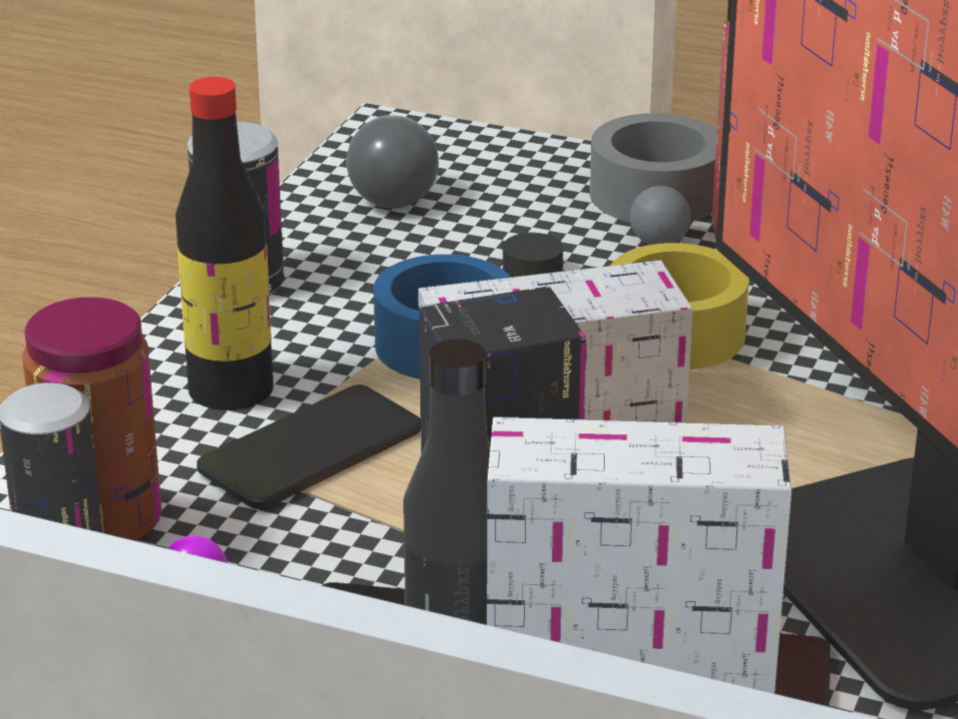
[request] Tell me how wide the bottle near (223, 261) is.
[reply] 0.06 m
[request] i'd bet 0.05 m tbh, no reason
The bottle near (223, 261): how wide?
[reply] 0.06 m
